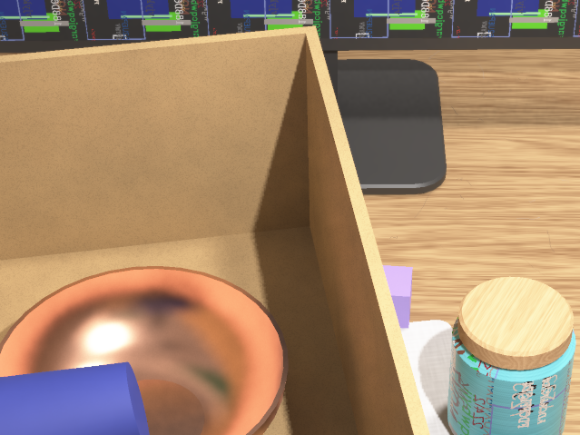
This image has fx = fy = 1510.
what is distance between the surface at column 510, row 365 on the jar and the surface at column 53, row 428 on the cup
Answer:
26.4 centimeters.
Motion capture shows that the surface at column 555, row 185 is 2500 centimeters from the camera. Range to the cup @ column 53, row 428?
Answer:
80.8 centimeters.
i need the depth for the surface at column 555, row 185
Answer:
Roughly 113.9 centimeters. The 2500 centimeters figure must have the wrong number or unit.
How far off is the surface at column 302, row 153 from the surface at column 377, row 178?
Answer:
9.6 centimeters.
